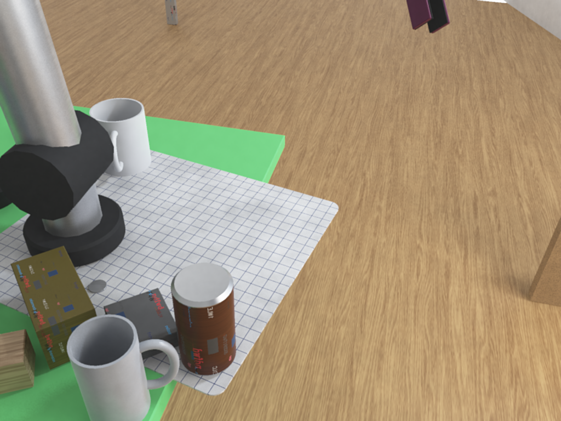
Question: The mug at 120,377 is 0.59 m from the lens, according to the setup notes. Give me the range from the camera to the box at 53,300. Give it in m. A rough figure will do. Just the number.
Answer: 0.7

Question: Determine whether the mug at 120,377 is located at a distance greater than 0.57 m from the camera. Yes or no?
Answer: Yes

